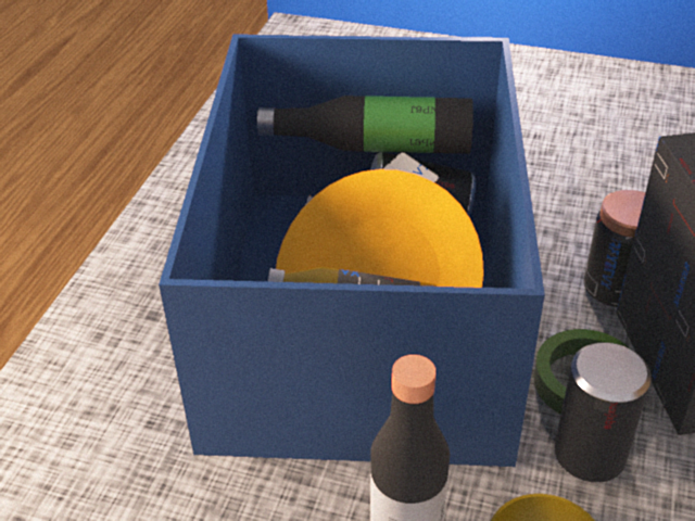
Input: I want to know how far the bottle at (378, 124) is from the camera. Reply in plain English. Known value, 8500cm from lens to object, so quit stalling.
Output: I think there's been a mix-up: it looks like 100.8cm, not 8500cm.
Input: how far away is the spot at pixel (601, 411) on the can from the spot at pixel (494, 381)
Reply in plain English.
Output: It's about 9.1cm.
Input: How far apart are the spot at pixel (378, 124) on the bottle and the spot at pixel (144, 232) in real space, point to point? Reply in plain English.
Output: Roughly 32.2cm.
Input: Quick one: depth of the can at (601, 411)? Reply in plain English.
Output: I'd estimate 79.3cm.
